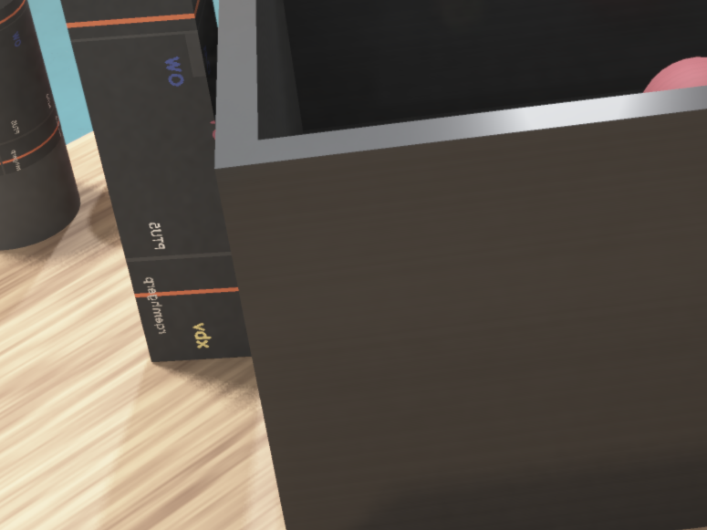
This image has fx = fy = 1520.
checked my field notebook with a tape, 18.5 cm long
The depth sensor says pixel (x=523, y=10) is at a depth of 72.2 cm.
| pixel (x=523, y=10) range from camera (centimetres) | 72.2 |
